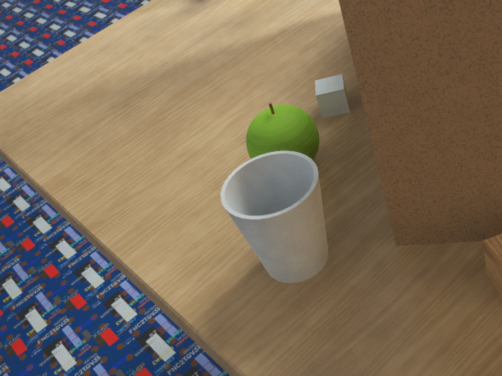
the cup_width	0.06 m
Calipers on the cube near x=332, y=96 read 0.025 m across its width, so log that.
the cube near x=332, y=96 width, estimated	0.025 m
